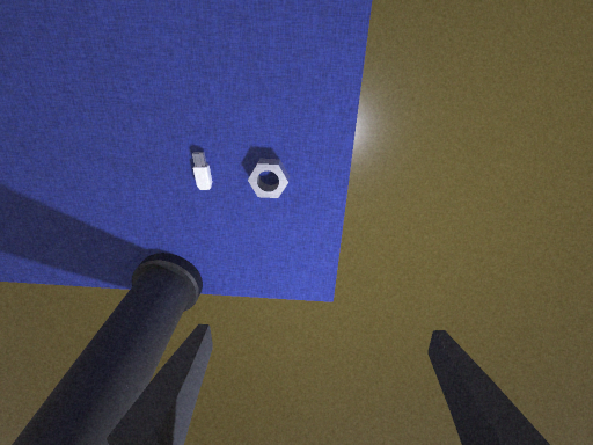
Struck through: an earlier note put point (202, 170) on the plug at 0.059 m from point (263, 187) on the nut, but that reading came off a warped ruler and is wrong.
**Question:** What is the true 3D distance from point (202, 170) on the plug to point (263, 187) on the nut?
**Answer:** The distance is about 0.07 m.

